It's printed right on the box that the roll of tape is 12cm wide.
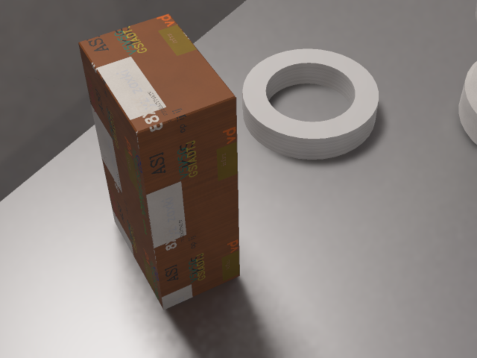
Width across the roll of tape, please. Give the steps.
Actual size ~ 12.0 cm (given)
So the width is 12.0 cm.
